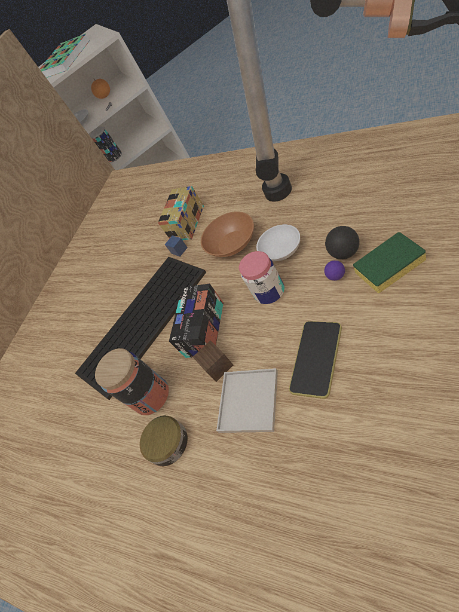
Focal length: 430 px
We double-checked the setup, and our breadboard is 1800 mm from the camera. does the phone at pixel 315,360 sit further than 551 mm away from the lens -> yes
